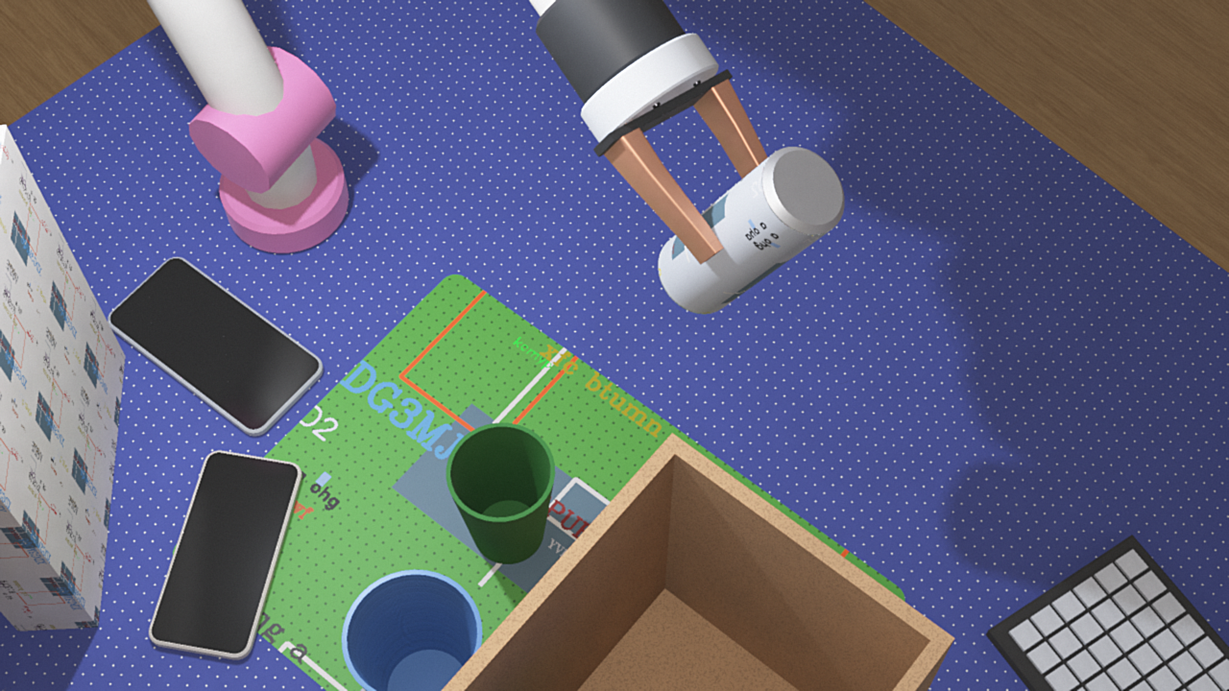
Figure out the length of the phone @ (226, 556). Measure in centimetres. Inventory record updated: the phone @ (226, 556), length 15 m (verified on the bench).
15 m can't be right. It looks like about 15 centimeters.

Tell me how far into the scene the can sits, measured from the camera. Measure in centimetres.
Estimated at 94 centimeters.

